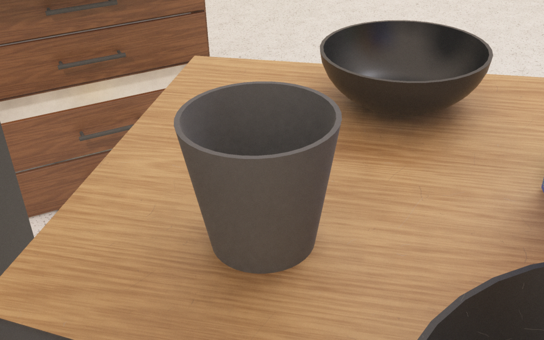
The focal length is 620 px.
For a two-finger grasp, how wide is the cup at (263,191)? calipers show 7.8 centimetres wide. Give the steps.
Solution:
Real size ≈ 7.8 cm (given)
So the width is 7.8 cm.
